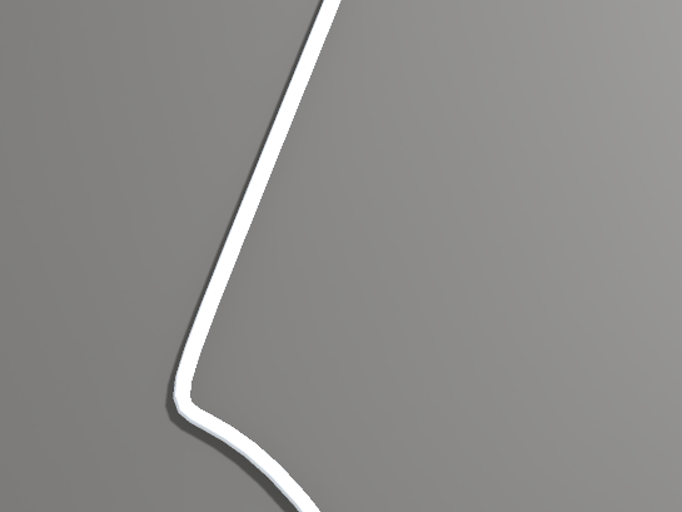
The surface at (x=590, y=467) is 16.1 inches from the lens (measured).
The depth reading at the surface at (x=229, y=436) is 16 inches.
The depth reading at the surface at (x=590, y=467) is 16.1 inches.
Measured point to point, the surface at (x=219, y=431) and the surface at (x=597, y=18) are 4.5 inches apart.
